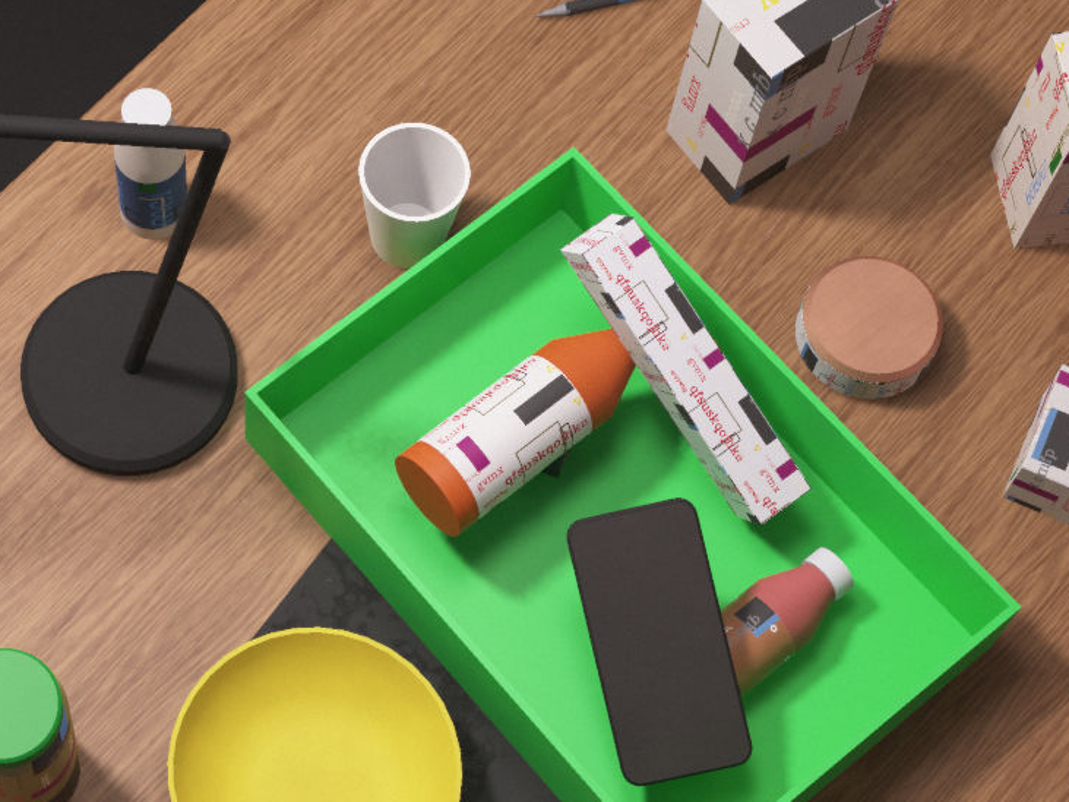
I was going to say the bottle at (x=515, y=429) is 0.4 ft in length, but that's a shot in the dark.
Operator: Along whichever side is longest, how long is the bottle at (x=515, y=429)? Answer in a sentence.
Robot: The longest visible dimension of the bottle at (x=515, y=429) is 0.5 ft.
